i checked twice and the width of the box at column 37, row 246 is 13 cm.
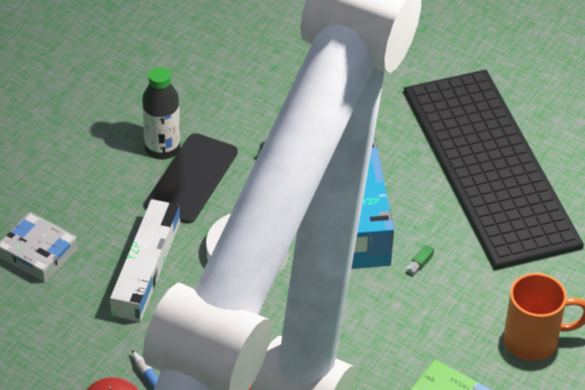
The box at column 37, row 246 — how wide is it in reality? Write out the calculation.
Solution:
Physical span ≈ 13.0 cm (your figure)
So the width is 13.0 cm.
